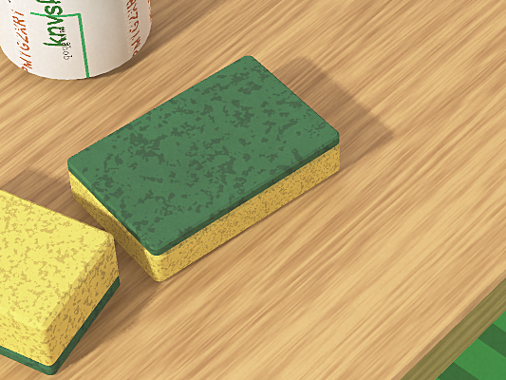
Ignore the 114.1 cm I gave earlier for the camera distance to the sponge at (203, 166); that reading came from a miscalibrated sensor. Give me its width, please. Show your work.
Distance from the camera ≈ 83.9 cm
Edges: (166, 102), (246, 228)
Size in pixels = sqrt((246 - 166)^2 + (228 - 102)^2) = 149 px
Focal length ≈ 1910 px
Actual size = distance from the camera * size in pixels / focal length = 83.9 * 149 / 1910 = 6.5 cm
